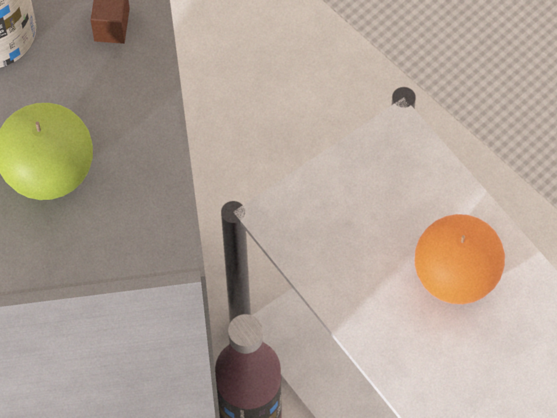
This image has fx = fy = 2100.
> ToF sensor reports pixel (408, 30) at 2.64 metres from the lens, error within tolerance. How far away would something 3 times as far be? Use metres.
7.92 metres
